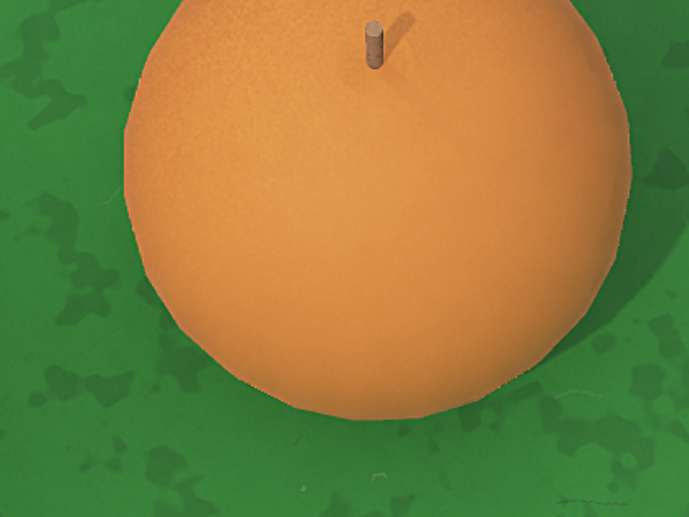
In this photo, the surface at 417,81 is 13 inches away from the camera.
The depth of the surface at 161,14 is 16 inches.
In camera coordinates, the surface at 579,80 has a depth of 13 inches.
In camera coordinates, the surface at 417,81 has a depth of 13 inches.
